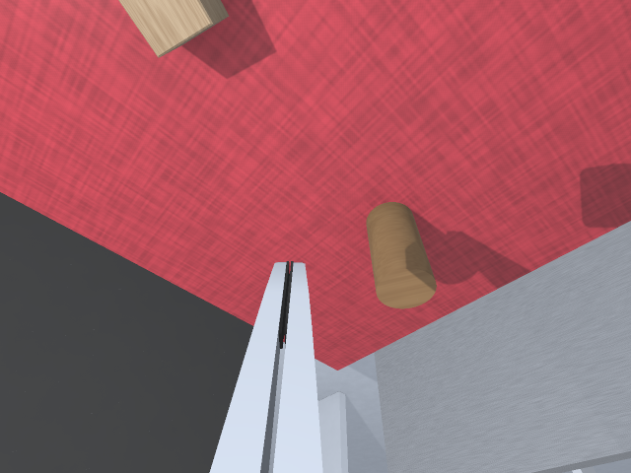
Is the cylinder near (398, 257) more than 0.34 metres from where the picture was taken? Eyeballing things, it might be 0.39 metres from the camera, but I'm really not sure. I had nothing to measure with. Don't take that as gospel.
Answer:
no
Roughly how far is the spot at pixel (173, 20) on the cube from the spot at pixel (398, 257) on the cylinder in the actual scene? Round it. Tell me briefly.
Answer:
It comes to 0.21 metres.
